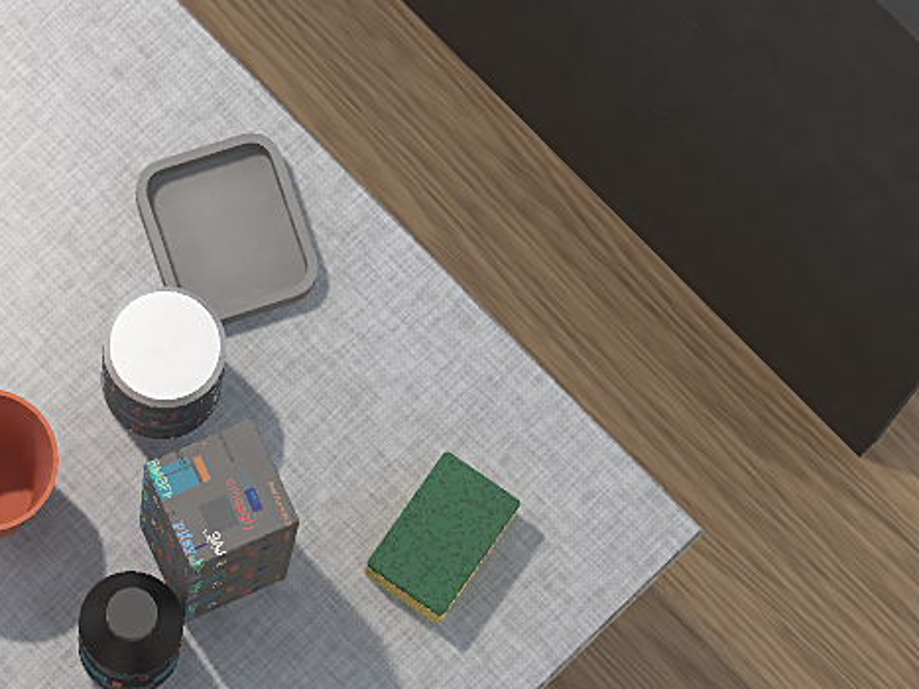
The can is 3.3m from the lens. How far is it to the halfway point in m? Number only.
1.65
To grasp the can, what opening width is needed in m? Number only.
0.07
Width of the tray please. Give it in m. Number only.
0.1
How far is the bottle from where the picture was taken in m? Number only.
3.25
